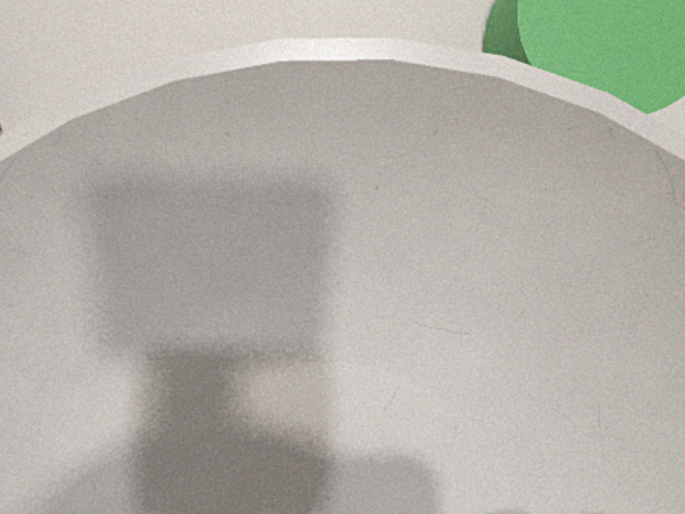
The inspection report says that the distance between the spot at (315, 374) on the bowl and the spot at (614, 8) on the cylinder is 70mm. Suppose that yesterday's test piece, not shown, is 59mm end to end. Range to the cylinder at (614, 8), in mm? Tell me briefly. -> Depth: 106mm.
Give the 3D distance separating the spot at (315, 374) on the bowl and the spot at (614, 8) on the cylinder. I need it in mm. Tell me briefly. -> Based on your figure, 70mm.
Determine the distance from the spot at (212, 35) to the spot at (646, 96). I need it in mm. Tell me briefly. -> It comes to 67mm.
